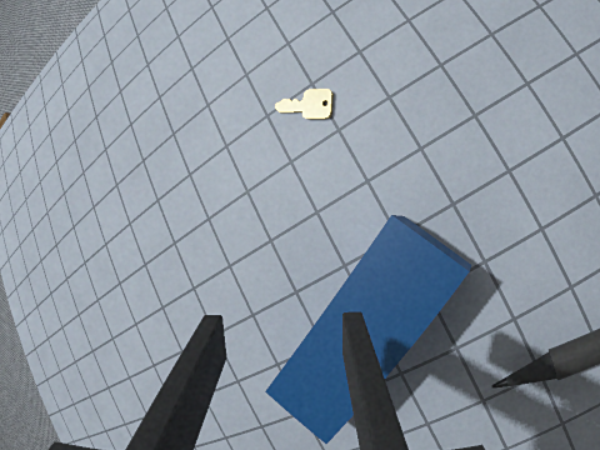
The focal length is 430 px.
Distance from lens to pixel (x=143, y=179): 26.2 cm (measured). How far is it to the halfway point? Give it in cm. That comes to 13.1 centimeters.
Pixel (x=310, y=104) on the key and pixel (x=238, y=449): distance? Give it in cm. 20.2 centimeters
